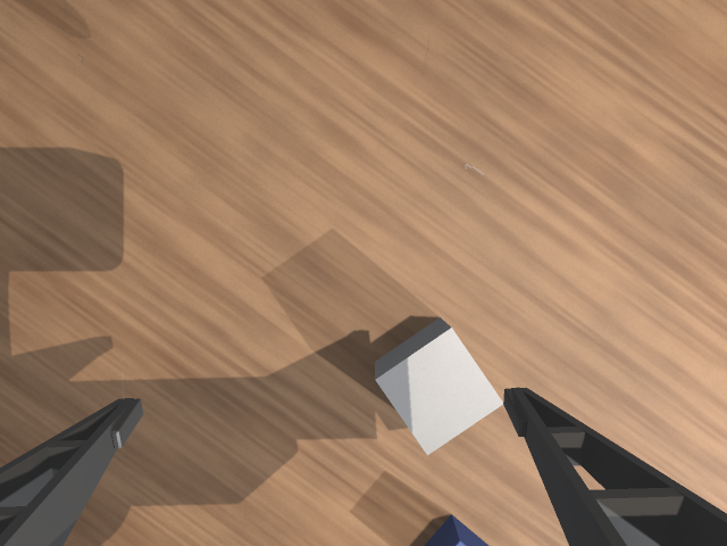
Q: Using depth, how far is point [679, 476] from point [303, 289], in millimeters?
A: 181
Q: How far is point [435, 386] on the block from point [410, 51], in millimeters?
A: 139
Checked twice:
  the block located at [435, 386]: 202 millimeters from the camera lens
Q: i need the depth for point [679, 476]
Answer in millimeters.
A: 236
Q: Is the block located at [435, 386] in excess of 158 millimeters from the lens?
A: yes
